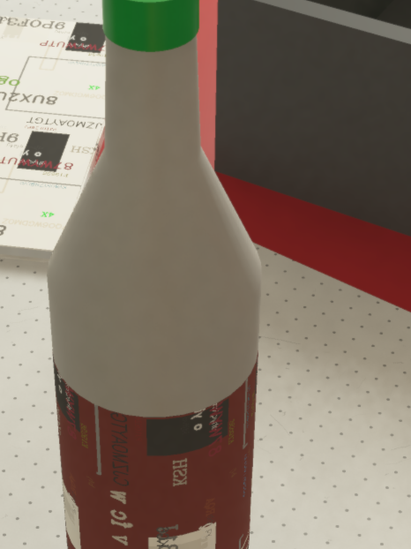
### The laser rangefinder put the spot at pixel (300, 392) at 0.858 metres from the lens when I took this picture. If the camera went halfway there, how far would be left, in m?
It works out to 0.429 metres.

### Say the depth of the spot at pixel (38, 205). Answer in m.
The camera sees the spot at pixel (38, 205) at a depth of 0.972 metres.

